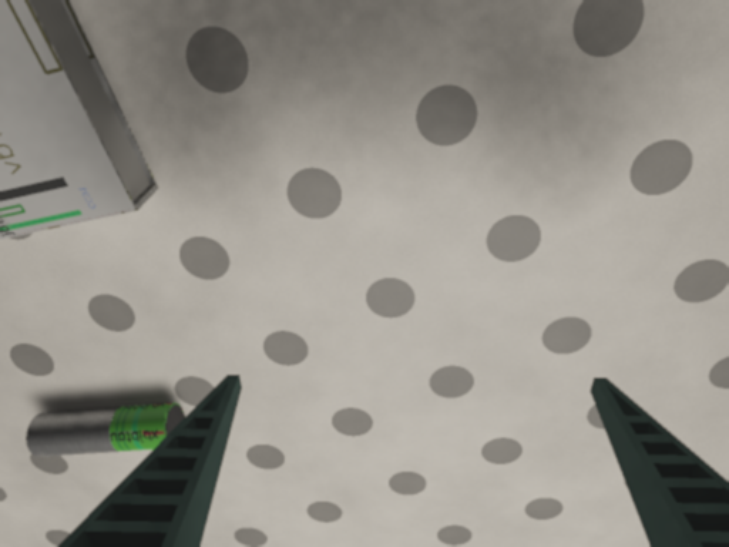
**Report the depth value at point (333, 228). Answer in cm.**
Around 20cm.

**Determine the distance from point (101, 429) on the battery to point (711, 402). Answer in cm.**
Around 27.9cm.

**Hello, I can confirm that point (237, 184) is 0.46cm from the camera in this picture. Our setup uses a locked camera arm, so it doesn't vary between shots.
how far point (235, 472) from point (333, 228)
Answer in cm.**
Around 16cm.

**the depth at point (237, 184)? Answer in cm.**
0.46cm can't be right. It looks like about 19.2cm.

